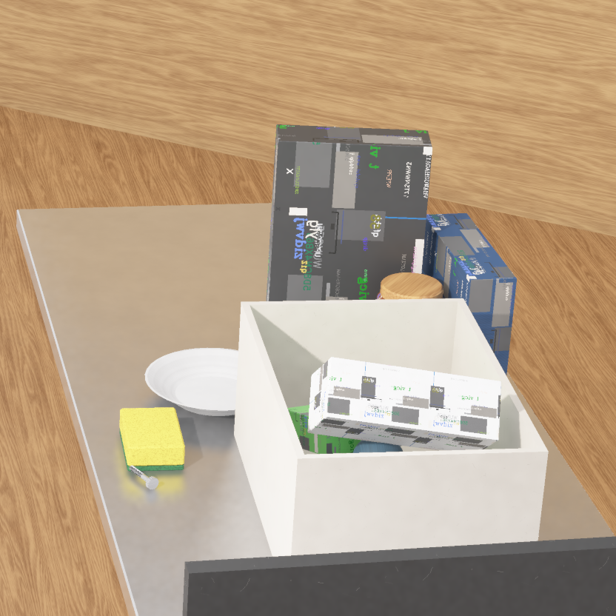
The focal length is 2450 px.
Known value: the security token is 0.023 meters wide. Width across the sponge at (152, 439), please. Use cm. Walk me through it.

Distance from the camera ≈ 276.7 cm
Opposite edges: (121, 439), (182, 438)
Size in the image = √((182 − 121)² + (439 − 438)²) = 61 px
Real size = distance from the camera × size in the image / focal length = 276.7 × 61 / 2450 = 6.9 cm
